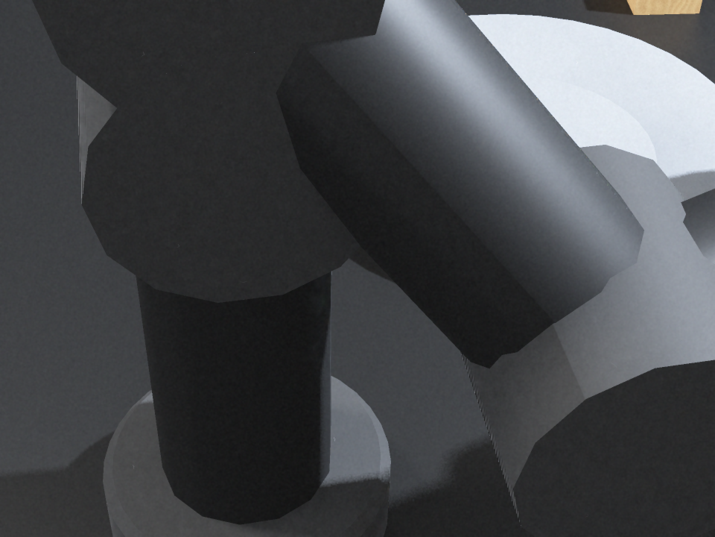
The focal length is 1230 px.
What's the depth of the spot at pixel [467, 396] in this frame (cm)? 53.8 centimetres
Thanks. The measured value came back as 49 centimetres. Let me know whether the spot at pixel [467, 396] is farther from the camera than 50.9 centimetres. no
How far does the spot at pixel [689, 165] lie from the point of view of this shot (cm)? 59 centimetres
